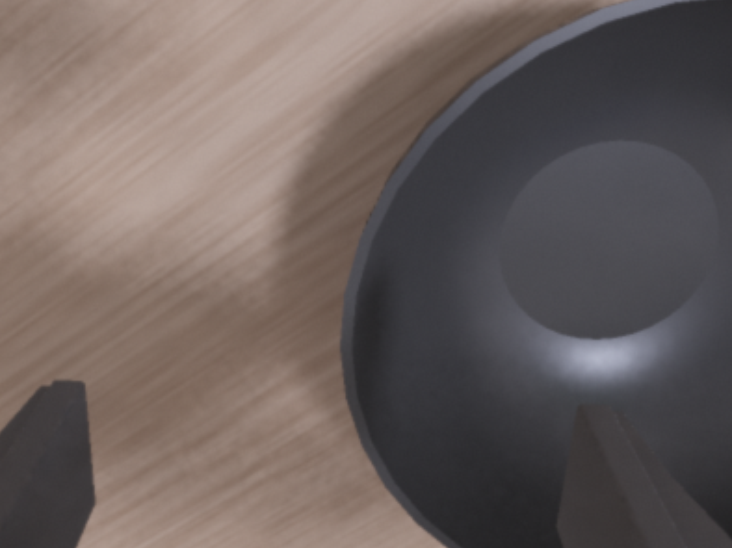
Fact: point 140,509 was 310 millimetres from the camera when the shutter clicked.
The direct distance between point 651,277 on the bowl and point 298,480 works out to 147 millimetres.
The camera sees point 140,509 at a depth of 310 millimetres.
